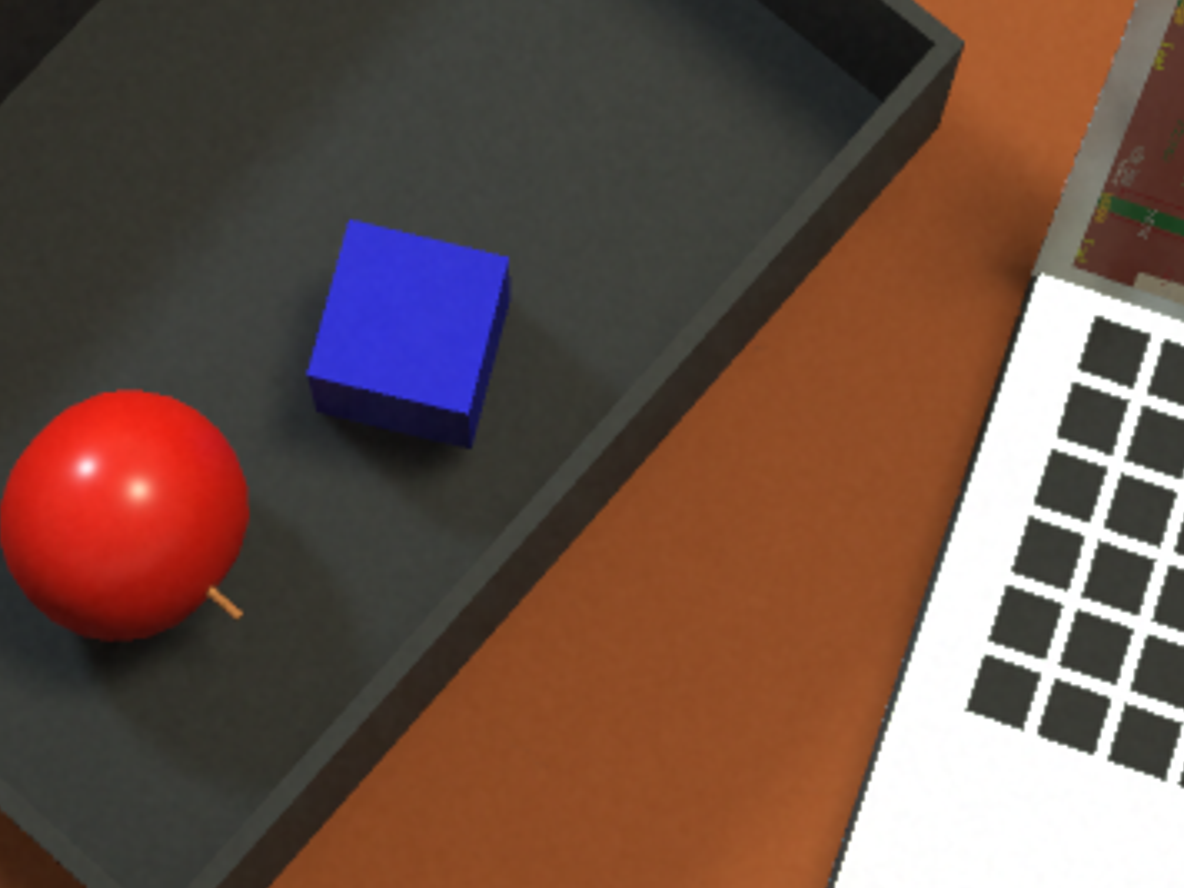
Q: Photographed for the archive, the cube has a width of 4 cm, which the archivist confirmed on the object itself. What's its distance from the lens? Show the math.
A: Physical size ≈ 4.0 cm (from the question)
Edges: (326, 313), (494, 355)
Size in pixels = √((494 − 326)² + (355 − 313)²) = 173 px
Focal length ≈ 4050 px
Depth = focal length × physical size / size in pixels = 4050 × 4.0 / 173 = 93.6 cm
